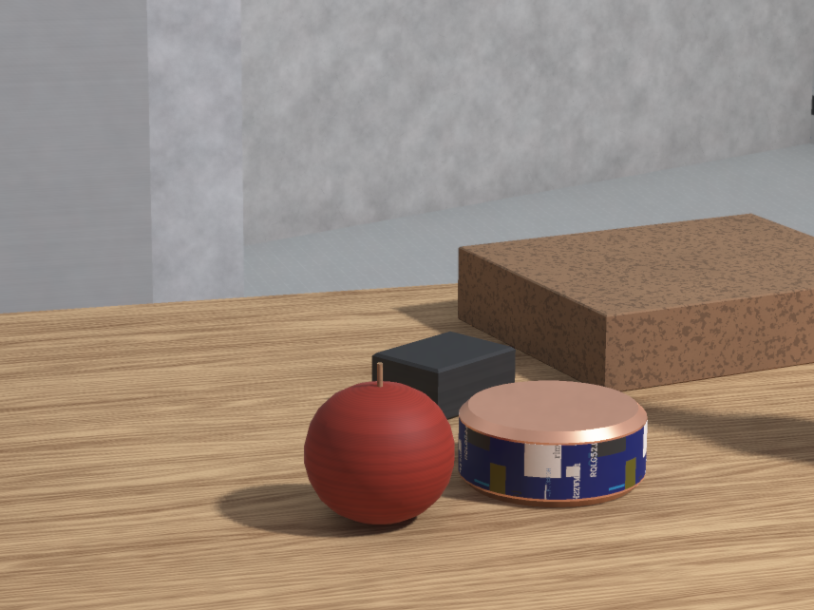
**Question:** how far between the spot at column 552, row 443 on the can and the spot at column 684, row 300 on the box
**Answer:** The distance is about 21.6 centimetres.

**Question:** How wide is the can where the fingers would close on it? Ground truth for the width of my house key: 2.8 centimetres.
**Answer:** Close to 8.3 centimetres.

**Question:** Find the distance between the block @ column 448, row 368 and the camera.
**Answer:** That's 127 centimetres.

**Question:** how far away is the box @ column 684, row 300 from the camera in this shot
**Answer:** Roughly 134.5 centimetres from the viewpoint.

